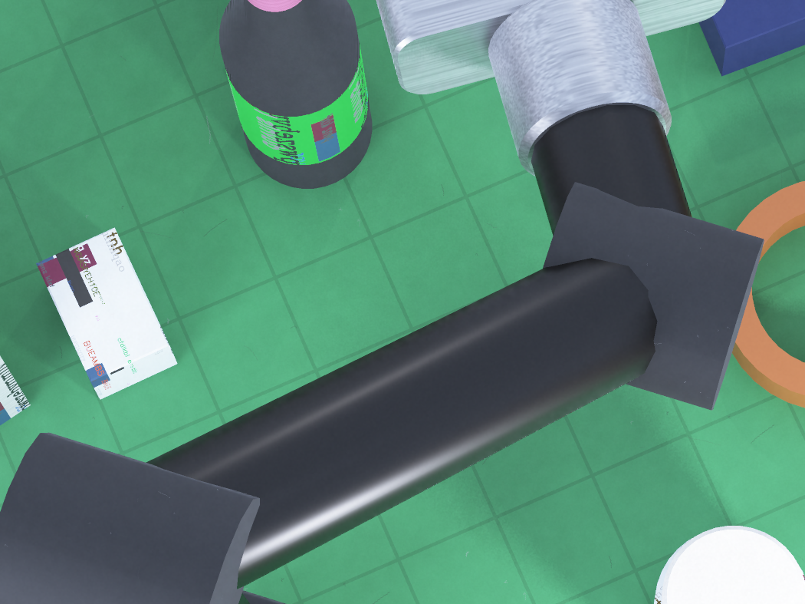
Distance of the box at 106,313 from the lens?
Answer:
172 centimeters.
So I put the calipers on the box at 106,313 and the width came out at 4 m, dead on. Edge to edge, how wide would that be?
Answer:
4 m can't be right. It looks like about 4 centimeters.
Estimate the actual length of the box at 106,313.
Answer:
7 centimeters.
